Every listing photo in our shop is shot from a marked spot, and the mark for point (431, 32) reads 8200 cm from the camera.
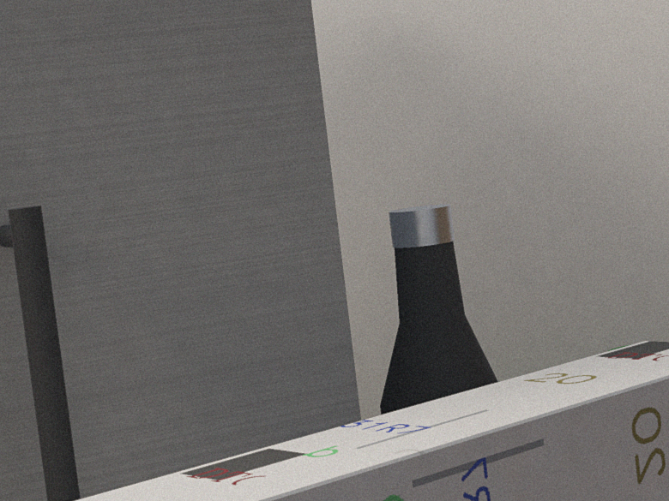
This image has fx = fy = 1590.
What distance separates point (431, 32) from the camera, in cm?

Roughly 91.3 cm. The 8200 cm figure must have the wrong number or unit.

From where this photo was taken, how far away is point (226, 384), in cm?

59.5 cm

